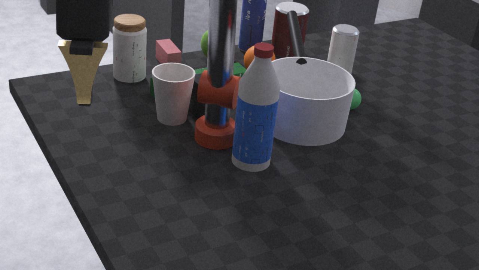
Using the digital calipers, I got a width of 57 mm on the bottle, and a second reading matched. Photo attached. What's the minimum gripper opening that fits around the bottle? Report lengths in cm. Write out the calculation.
Physical span ~ 5.7 cm (given)
Answer: 5.7 cm
